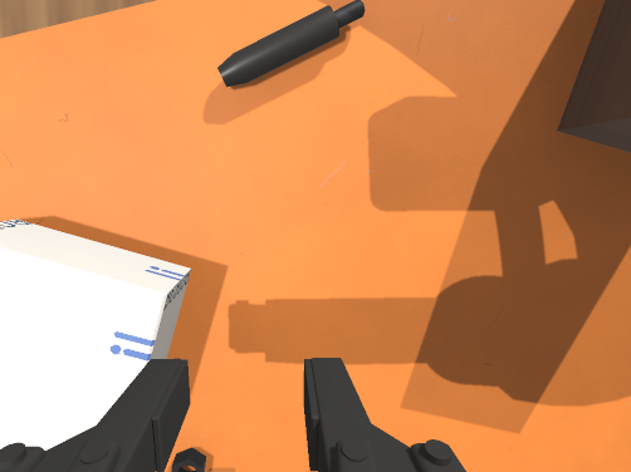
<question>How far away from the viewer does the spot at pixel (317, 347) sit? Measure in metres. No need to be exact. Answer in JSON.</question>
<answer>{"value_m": 0.14}</answer>
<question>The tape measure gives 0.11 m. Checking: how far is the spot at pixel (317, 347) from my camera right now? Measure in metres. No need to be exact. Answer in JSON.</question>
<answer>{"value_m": 0.11}</answer>
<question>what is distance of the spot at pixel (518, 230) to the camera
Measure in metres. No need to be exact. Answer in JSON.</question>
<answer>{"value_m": 0.11}</answer>
